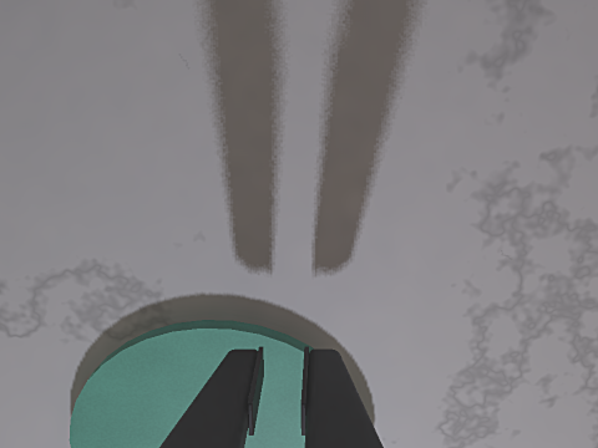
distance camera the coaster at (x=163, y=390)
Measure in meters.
0.157
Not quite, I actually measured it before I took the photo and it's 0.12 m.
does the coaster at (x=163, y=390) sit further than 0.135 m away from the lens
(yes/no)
no
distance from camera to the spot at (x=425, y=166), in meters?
0.099
